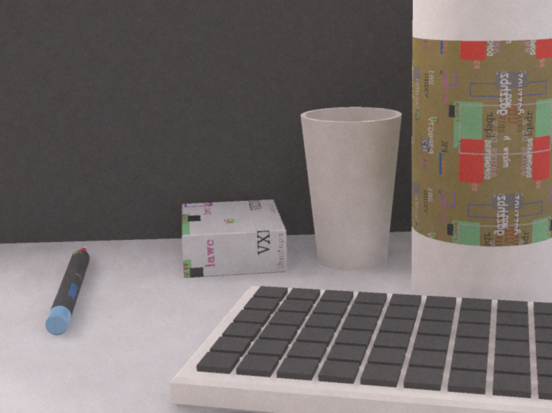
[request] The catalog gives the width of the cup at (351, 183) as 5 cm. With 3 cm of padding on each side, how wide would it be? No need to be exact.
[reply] 11 cm
